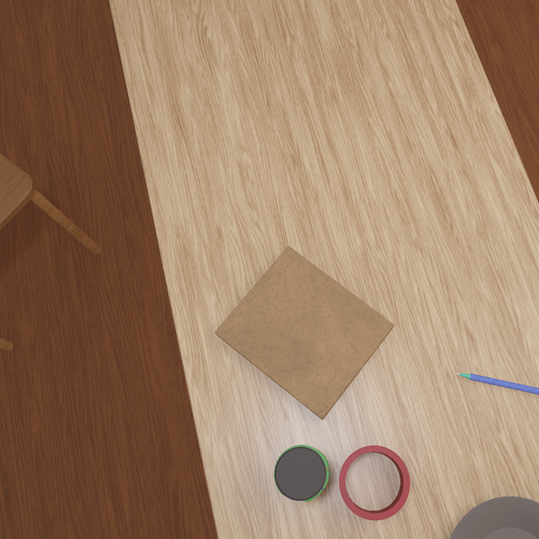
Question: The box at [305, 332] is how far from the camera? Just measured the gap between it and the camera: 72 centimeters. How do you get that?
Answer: Distance = 72.0 cm (as stated)
So the depth is 72.0 cm.
